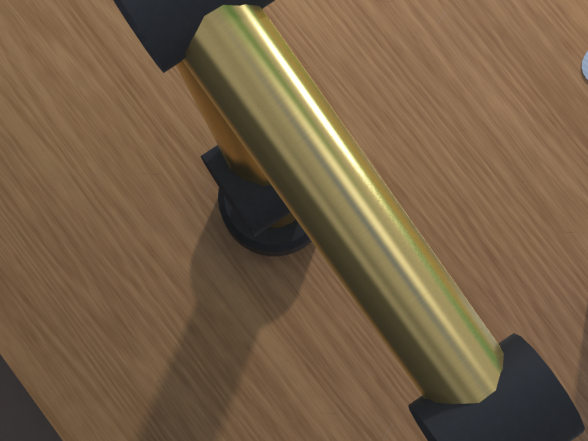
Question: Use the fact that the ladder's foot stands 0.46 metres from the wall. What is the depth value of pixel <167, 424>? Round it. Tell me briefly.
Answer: About 0.86 metres.

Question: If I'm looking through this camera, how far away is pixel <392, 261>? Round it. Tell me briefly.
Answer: Maybe 0.58 metres.

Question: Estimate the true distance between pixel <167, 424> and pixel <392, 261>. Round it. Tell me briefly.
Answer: It comes to 0.33 metres.

